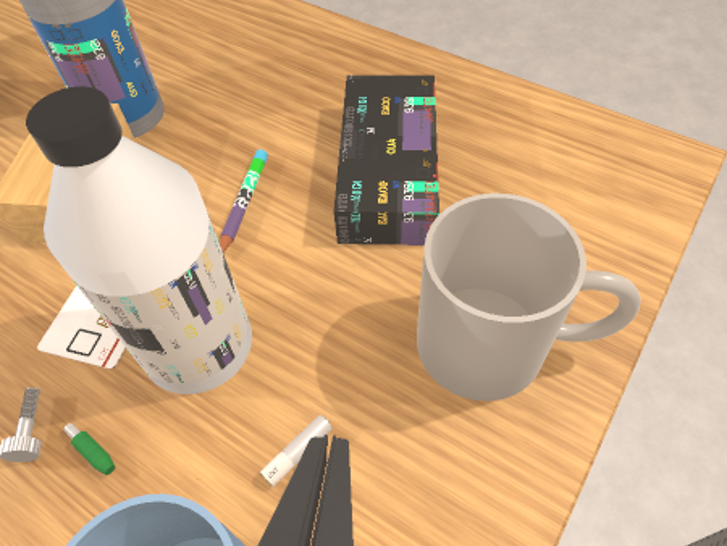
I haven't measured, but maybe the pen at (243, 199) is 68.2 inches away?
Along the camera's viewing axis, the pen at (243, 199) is 16.5 inches out.
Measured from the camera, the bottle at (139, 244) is 9.5 inches away.
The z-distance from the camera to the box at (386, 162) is 15.7 inches.
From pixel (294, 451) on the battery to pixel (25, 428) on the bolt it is 5.9 inches.
